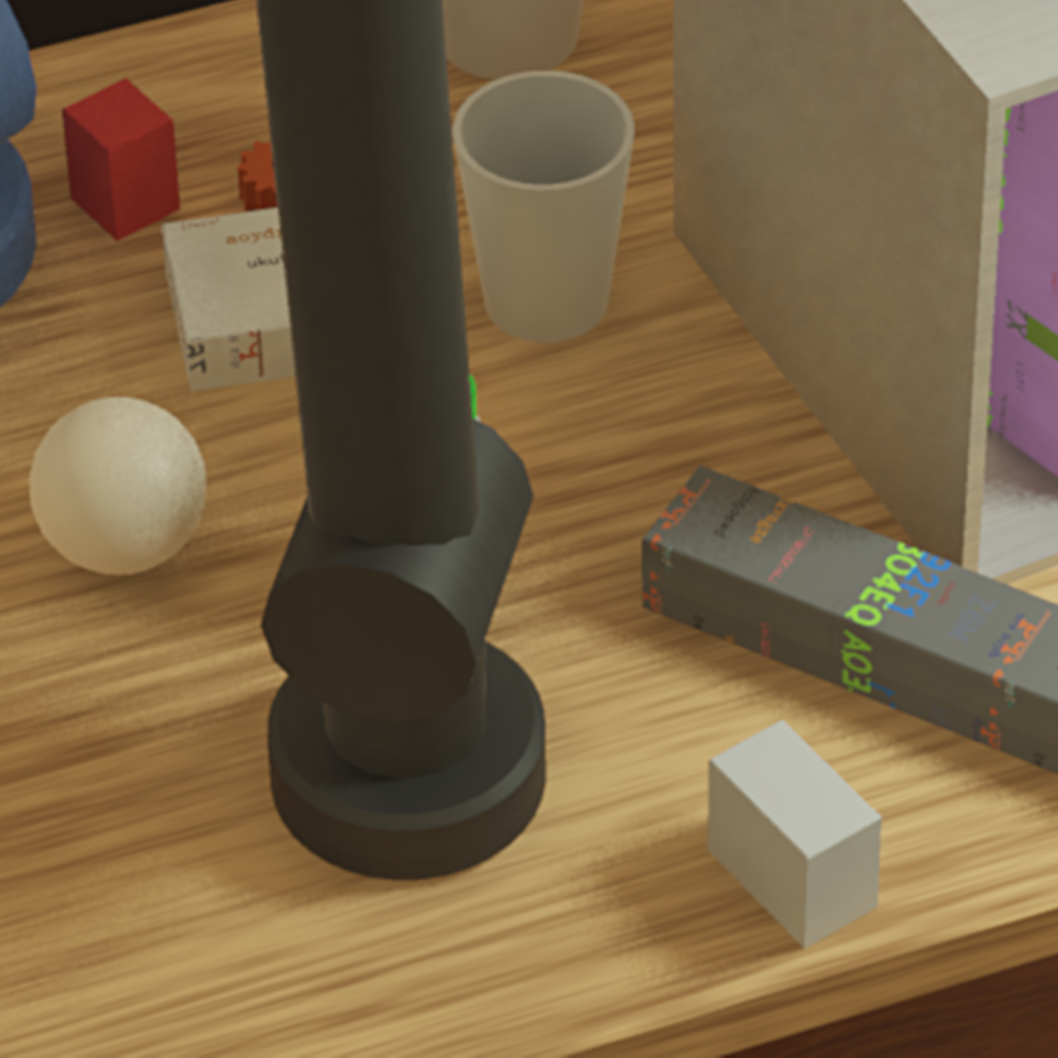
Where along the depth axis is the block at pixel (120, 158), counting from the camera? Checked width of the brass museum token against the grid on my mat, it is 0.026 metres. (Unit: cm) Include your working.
Physical size: about 4.4 cm
Endpoints: (68, 165), (175, 154)
Apparent size = sqrt((175 - 68)^2 + (165 - 154)^2) = 108 px
Focal length: about 5310 px
Distance = focal length * physical size / apparent size = 5310 * 4.4 / 108 = 216.3 cm
